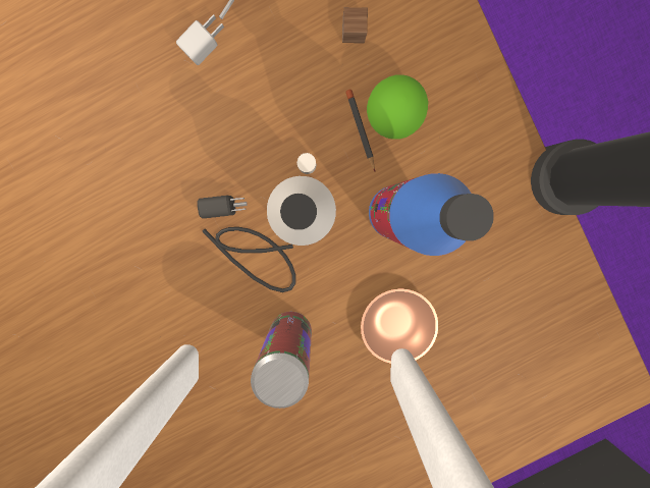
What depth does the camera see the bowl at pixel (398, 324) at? 44.1 cm
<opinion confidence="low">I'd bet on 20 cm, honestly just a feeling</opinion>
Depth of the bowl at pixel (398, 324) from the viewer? 44.1 cm
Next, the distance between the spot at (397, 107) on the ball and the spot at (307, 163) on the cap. 11.5 cm
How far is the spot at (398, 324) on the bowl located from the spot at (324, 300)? 10 cm
